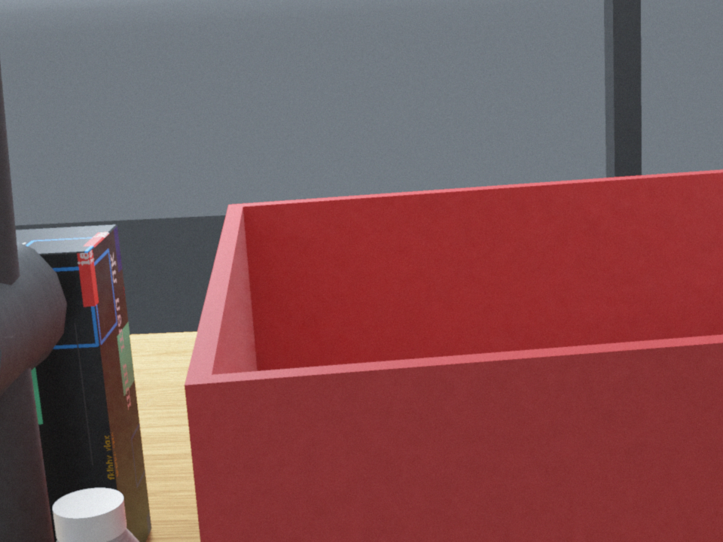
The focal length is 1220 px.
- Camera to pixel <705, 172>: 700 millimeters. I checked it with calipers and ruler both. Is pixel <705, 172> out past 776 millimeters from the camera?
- Nope.
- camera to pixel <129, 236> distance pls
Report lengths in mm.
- 3862 millimeters.
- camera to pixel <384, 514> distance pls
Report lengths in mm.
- The depth is 411 millimeters.
